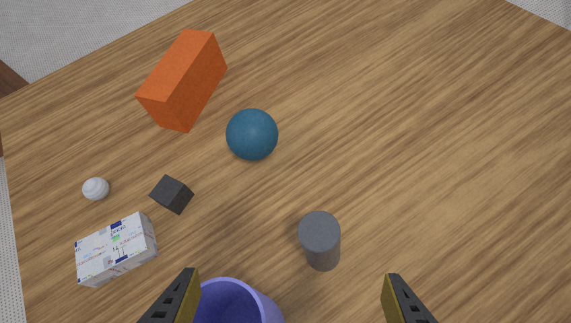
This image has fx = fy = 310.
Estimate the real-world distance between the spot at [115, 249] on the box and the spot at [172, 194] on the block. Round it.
8 cm.

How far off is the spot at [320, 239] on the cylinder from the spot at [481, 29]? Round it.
43 cm.

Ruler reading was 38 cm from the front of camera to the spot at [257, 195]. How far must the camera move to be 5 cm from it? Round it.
33 cm.

